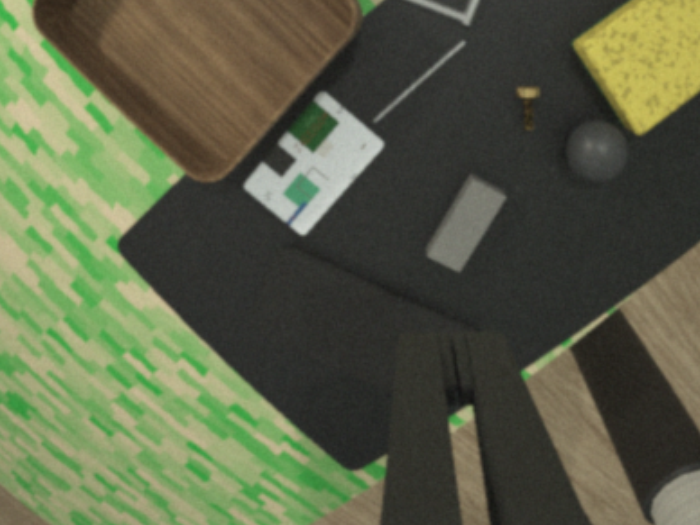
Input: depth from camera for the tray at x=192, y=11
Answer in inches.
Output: Looks like 13.6 inches.
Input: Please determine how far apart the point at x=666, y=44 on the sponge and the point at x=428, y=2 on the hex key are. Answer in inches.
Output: 5.9 inches or so.
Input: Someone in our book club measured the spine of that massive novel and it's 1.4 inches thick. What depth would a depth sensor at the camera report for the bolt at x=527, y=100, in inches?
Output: It's about 13.5 inches away.
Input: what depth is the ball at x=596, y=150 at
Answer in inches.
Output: It's roughly 12.8 inches from the lens.
